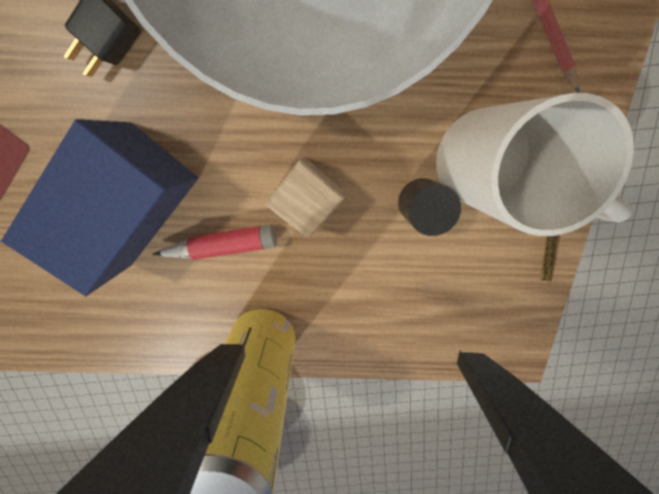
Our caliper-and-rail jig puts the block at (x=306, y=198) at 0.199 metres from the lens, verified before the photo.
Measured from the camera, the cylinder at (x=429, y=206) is 0.204 metres away.
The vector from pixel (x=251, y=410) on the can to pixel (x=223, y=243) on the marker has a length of 0.111 metres.
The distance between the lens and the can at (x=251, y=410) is 0.169 metres.
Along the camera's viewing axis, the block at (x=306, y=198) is 0.199 metres out.
